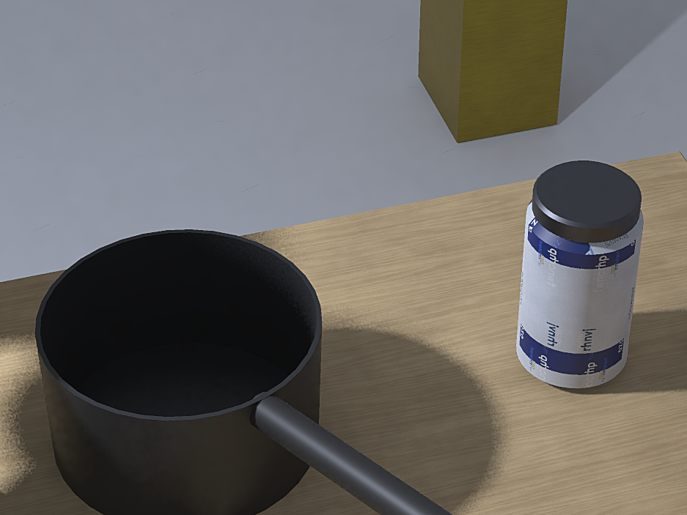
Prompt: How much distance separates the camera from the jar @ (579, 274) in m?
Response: 1.27

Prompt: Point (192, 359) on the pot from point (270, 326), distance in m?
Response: 0.06

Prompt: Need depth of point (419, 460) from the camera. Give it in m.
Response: 1.29

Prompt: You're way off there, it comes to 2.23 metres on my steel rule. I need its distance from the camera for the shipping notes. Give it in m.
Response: 2.23

